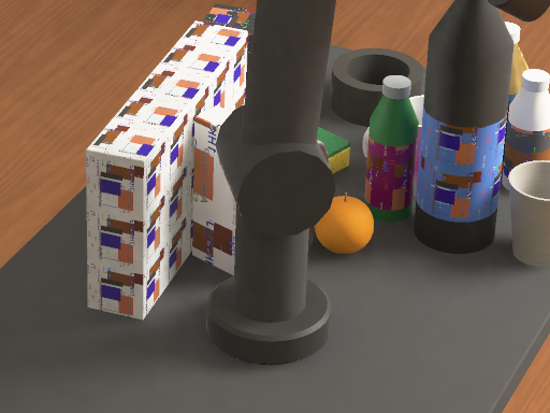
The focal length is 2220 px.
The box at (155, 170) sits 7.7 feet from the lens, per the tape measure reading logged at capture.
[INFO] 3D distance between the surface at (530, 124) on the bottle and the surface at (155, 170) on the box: 1.7 feet.
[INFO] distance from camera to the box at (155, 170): 7.7 feet.
